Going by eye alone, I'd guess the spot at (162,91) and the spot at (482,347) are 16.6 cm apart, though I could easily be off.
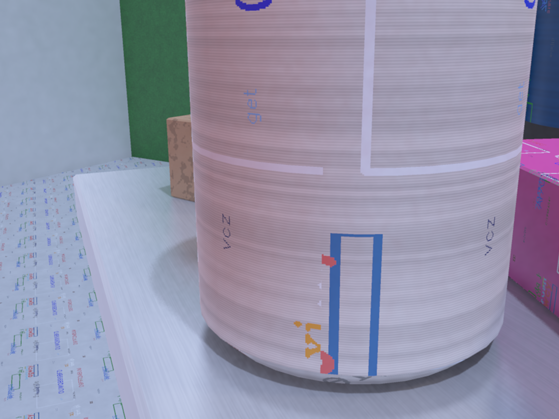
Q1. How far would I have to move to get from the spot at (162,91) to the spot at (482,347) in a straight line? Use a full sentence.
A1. Taking depth into account, the spot at (162,91) and the spot at (482,347) are 413.8 cm apart.

